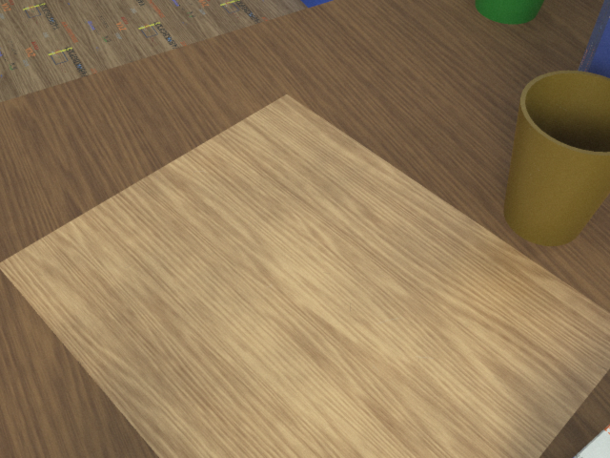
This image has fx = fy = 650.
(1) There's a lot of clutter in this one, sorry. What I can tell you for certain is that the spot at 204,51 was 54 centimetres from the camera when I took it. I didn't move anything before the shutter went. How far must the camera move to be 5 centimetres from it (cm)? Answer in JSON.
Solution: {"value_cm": 49}
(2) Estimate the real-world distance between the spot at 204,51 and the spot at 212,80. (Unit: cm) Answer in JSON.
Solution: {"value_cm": 4}
